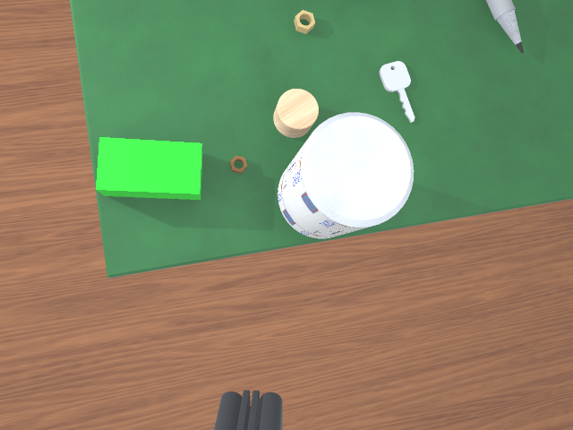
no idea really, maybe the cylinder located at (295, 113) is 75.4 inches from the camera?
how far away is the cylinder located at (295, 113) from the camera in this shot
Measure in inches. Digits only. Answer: 14.5
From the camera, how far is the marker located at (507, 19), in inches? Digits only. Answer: 16.7
